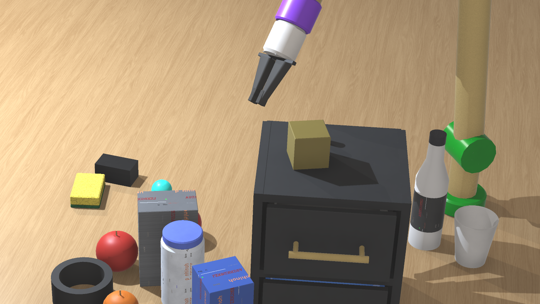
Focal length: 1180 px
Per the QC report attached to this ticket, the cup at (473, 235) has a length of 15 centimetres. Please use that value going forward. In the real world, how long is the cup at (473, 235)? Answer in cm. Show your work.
True span = 15.0 cm, as given
No estimate is needed, so the answer is 15.0 cm.
